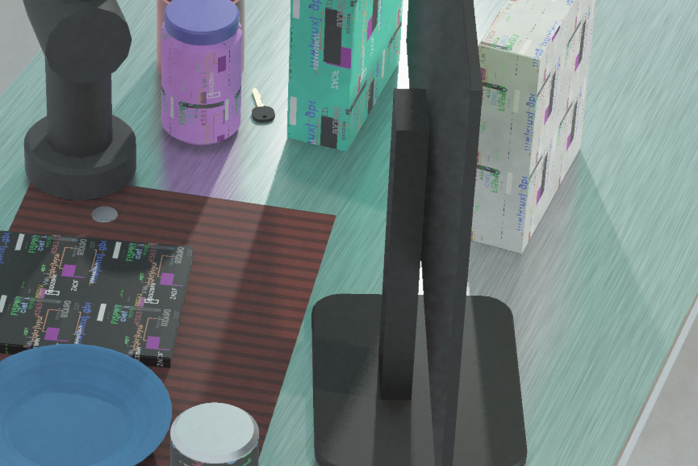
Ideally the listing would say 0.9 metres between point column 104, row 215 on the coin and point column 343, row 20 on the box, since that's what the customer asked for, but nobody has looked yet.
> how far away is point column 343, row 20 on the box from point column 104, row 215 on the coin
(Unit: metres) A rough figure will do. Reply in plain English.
0.3 metres
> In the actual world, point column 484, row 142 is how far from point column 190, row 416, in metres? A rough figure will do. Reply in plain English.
I'd say 0.4 metres.
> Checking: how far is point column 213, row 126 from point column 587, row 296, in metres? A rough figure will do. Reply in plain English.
Straight line: 0.4 metres.
